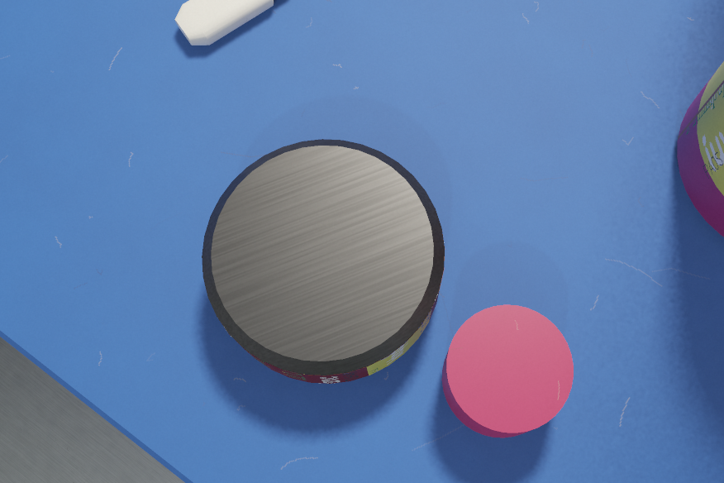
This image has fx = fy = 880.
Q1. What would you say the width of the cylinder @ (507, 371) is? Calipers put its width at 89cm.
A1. About 4.2cm, going by the photo. Is 89cm a typo?

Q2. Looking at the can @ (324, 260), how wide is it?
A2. Somewhere near 8.4cm.

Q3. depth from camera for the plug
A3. Somewhere near 36.1cm.

